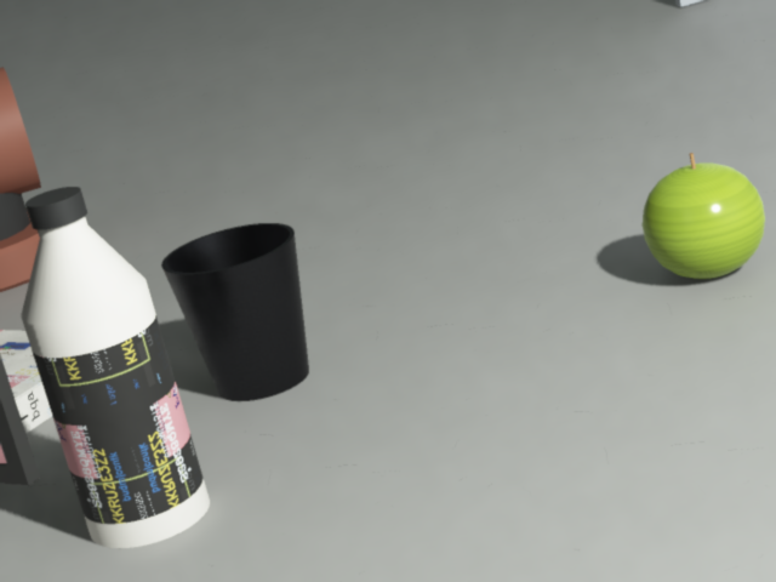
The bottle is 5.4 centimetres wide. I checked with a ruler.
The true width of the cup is 5.8 centimetres.
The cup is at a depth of 90 centimetres.
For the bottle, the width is 5.4 centimetres.
